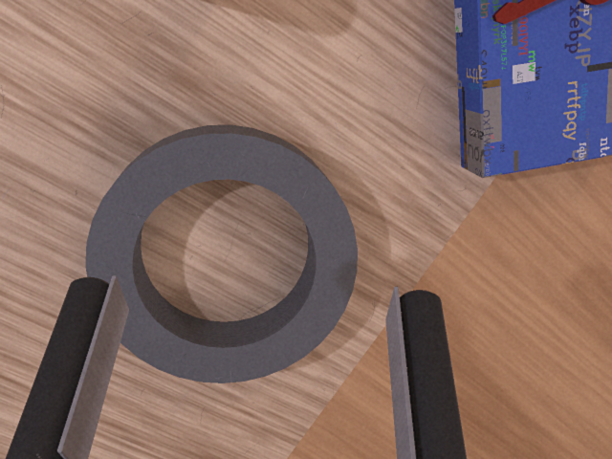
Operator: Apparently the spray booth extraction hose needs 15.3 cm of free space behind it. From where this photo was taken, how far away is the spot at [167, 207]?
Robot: 24.2 cm.
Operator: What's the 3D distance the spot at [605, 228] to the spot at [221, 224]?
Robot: 19.2 cm.
